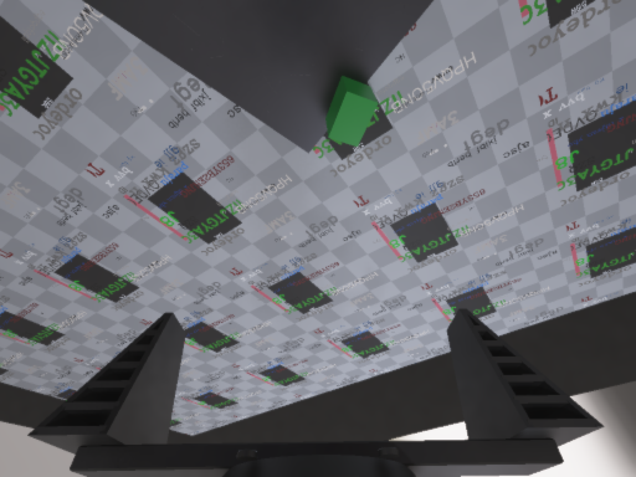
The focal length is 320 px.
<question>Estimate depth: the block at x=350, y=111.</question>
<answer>291 mm.</answer>
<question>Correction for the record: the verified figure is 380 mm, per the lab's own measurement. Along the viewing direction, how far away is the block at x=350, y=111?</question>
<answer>380 mm.</answer>
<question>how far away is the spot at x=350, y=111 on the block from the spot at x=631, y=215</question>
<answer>592 mm.</answer>
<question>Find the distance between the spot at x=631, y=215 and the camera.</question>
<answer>595 mm.</answer>
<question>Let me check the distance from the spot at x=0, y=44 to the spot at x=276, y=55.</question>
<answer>313 mm.</answer>
